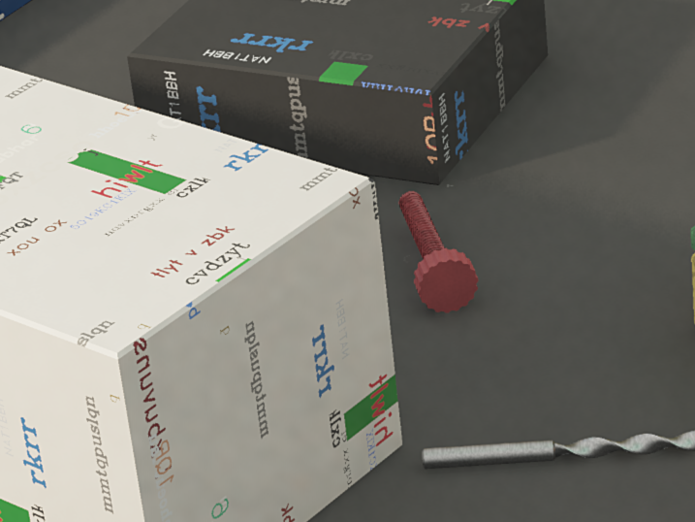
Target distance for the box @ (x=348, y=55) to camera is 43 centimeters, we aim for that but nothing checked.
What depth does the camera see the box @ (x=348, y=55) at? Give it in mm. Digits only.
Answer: 722
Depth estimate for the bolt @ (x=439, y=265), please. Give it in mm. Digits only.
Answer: 654
